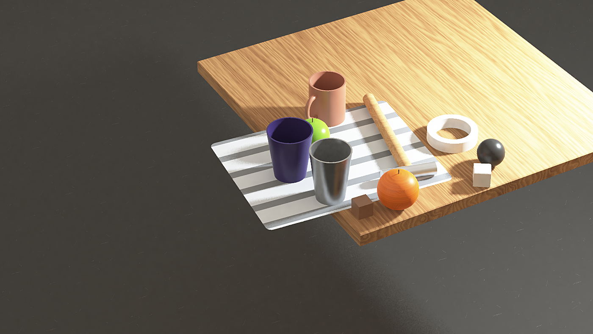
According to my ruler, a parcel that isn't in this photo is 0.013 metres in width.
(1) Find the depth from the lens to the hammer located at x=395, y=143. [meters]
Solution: 3.1 metres
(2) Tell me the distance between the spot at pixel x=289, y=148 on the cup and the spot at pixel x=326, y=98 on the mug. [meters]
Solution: 0.2 metres
